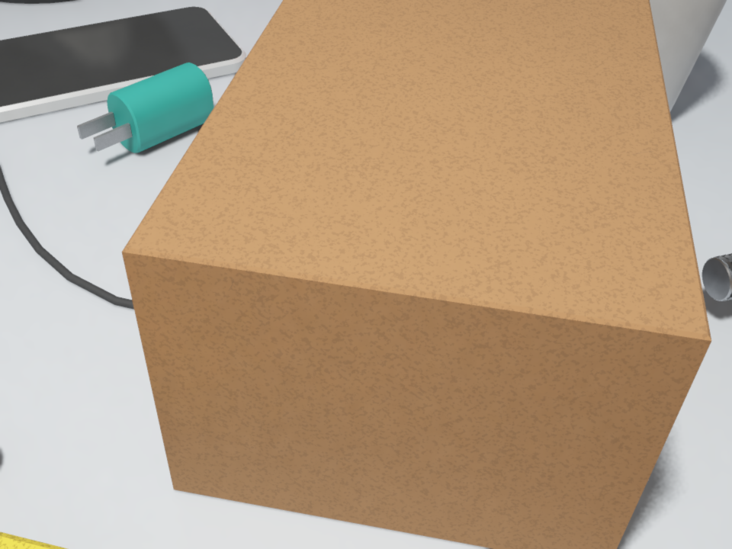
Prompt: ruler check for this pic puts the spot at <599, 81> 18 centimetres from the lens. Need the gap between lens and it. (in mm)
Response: 180

